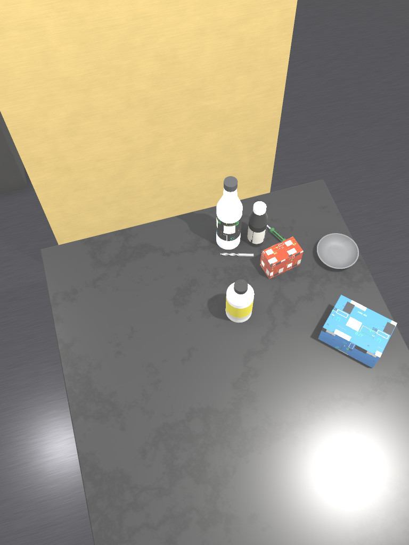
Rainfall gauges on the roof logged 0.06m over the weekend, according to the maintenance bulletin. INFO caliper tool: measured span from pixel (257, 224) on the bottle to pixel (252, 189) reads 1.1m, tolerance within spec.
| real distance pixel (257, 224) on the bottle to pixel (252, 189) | 1.1m |
